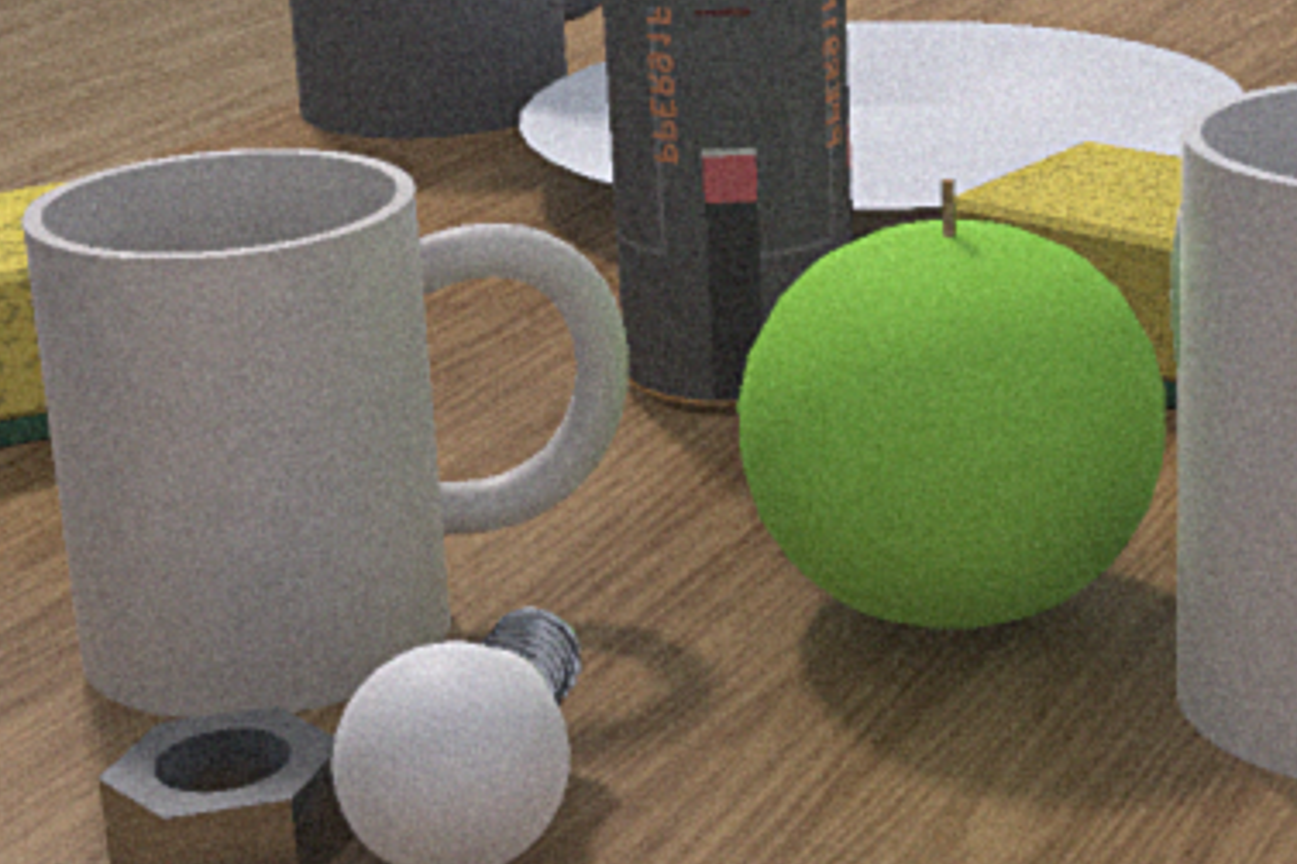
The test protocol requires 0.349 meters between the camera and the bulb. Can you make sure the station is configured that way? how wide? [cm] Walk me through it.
Depth: about 41.6 cm
Edges: (340, 802), (562, 717)
Span in the image = sqrt((562 - 340)^2 + (802 - 717)^2) = 238 px
Focal length: about 2770 px
Actual span = depth * span in the image / focal length = 41.6 * 238 / 2770 = 3.6 cm
